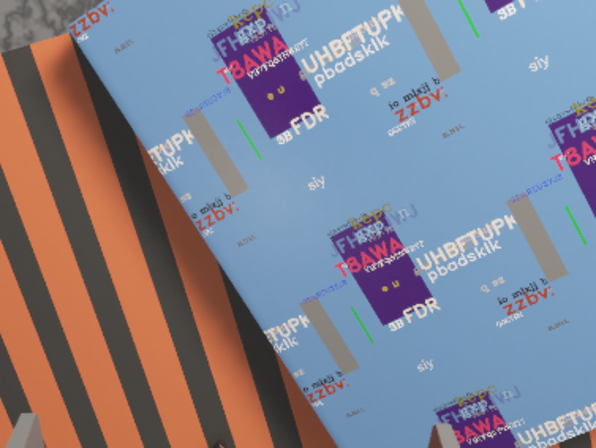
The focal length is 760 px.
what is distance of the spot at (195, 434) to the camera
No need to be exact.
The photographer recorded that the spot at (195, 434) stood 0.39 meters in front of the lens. 0.39 meters
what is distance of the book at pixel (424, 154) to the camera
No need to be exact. around 0.31 meters
